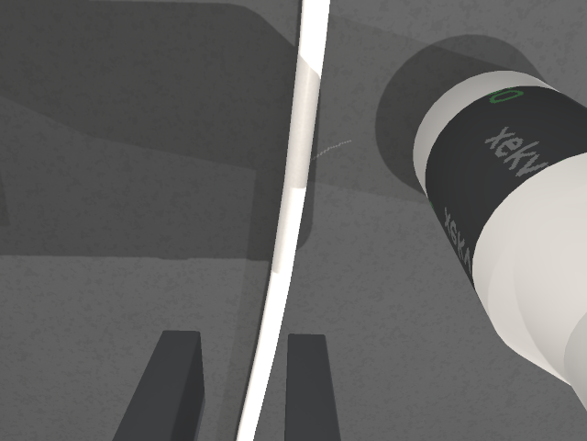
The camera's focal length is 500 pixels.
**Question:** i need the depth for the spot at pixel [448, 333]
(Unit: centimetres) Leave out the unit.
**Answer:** 17.8

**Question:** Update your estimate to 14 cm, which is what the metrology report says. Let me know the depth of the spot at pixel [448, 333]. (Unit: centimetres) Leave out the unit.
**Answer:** 14

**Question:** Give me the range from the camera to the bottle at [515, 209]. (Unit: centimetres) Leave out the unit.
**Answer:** 6.8

